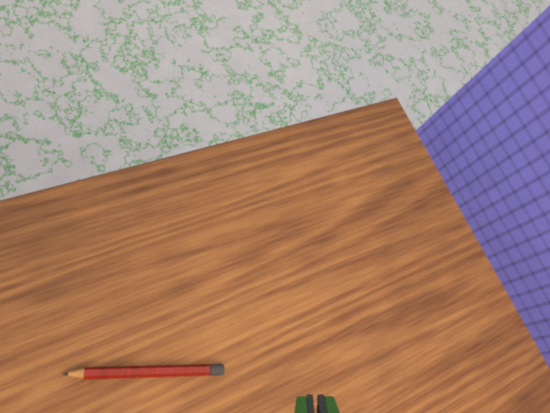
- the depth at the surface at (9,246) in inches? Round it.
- 16 inches.
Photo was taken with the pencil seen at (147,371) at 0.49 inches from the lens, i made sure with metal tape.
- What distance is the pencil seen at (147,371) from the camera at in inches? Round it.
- I think there's been a mix-up: it looks like 15 inches, not 0.49 inches.
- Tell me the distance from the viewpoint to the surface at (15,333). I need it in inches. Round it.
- 15 inches.
